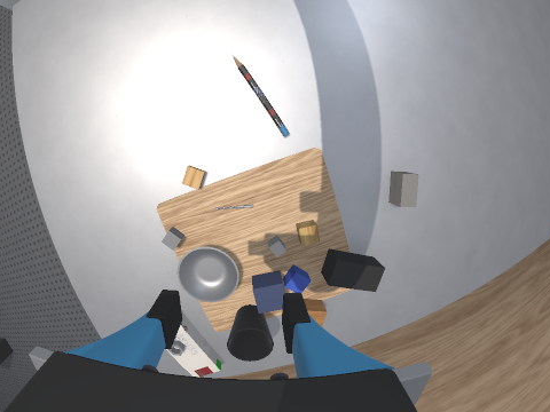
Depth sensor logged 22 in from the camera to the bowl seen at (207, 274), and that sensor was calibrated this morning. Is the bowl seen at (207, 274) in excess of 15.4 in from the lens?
yes

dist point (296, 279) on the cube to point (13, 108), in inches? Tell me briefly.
It comes to 86.3 in.

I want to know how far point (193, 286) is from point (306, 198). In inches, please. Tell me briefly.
12.1 in

